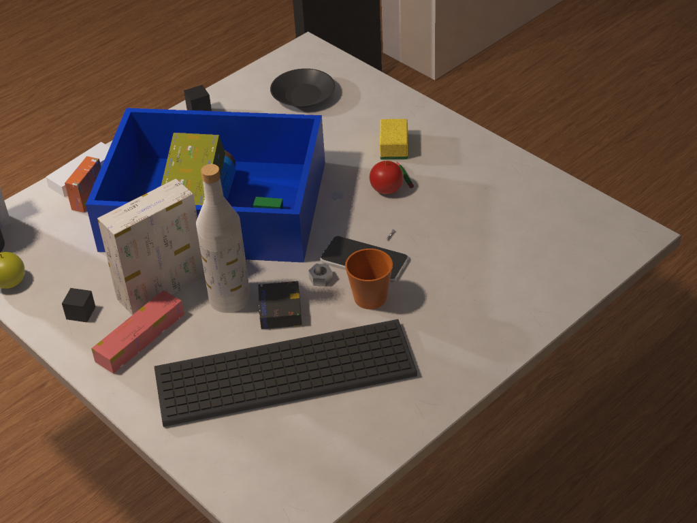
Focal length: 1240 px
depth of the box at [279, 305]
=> 2.2m
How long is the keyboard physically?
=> 0.43m
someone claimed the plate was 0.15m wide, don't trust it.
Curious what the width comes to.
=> 0.14m
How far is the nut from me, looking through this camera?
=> 2.29m
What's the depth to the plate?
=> 2.73m
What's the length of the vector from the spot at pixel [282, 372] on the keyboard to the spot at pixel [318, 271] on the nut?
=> 0.26m
